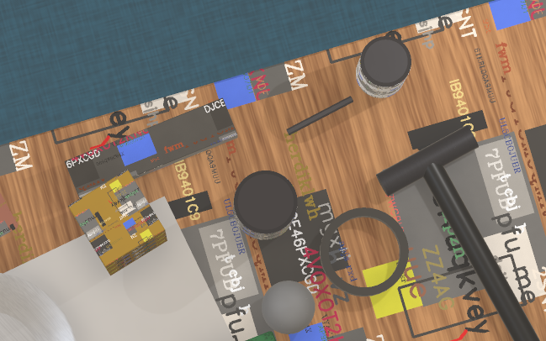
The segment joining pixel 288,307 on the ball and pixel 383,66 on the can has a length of 0.28 metres.
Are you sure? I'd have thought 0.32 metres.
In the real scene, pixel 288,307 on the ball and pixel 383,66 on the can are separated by 0.28 metres, point to point.
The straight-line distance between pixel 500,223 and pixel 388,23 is 0.82 metres.
